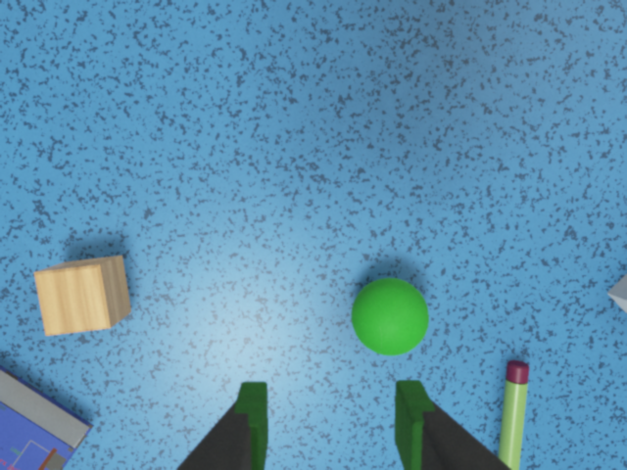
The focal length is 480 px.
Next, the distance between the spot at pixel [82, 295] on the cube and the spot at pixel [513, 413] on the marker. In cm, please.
~25.3 centimetres

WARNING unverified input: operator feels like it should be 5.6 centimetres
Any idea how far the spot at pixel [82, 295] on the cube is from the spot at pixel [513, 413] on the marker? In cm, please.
~25.3 centimetres

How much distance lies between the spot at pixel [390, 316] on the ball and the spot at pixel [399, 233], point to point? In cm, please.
~5.8 centimetres

